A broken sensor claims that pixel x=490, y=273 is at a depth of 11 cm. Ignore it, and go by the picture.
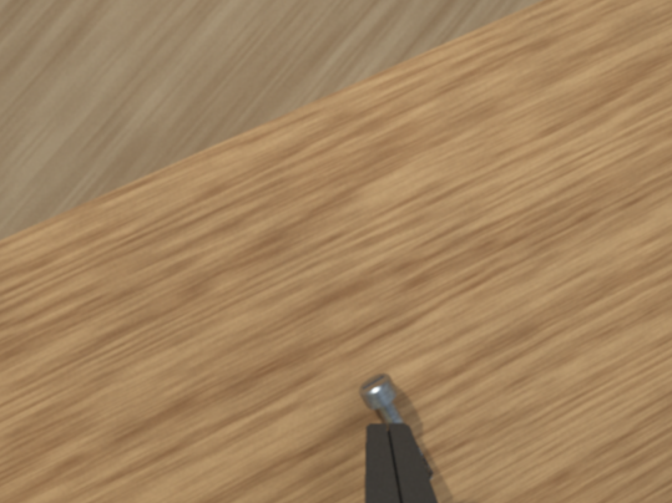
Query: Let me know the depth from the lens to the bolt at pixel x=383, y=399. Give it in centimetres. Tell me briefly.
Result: Roughly 13 cm from the viewpoint.
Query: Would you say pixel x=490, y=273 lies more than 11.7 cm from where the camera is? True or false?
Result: true
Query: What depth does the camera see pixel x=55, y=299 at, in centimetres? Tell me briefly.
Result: Around 12.5 cm.
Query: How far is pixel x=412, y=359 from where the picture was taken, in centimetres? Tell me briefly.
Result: I'd estimate 14 cm.
